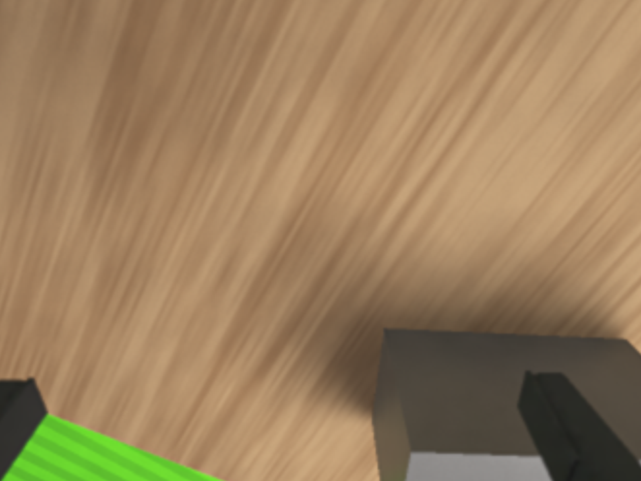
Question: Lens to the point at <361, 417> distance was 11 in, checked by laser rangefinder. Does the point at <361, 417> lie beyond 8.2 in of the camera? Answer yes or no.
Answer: yes

